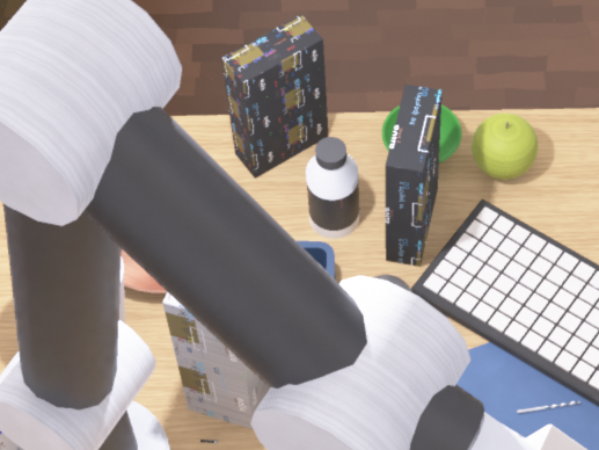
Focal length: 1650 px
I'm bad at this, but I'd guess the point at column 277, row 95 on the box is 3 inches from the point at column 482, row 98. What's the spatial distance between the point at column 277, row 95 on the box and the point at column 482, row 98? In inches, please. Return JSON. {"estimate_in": 48.7}
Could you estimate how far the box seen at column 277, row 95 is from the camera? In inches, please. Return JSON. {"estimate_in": 64.1}
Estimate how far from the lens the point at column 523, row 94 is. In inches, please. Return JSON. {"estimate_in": 110.9}
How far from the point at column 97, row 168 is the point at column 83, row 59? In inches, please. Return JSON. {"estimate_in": 2.4}
